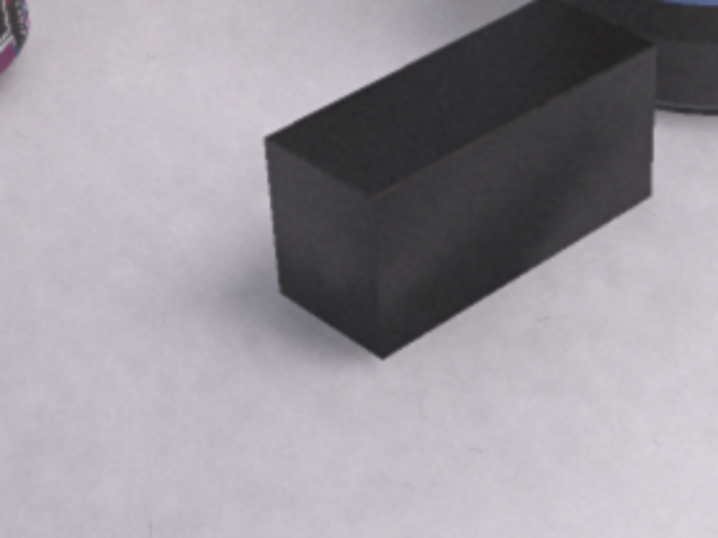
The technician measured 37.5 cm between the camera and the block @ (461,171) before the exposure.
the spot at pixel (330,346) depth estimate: 38.8 cm.
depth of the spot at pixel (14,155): 44.8 cm.
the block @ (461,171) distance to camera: 37.5 cm.
